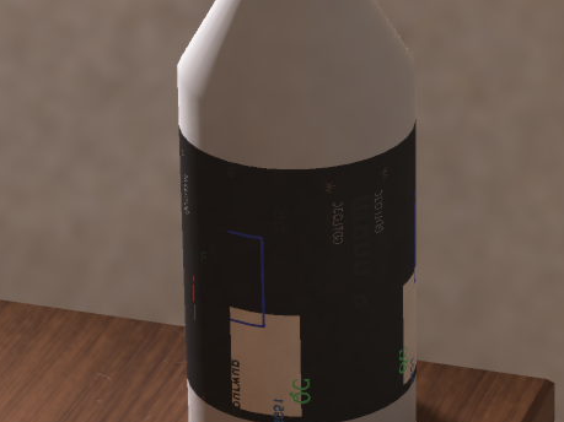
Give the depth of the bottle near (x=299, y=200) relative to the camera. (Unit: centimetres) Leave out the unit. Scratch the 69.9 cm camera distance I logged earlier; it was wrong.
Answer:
88.1
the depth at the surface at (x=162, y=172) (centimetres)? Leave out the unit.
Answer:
111
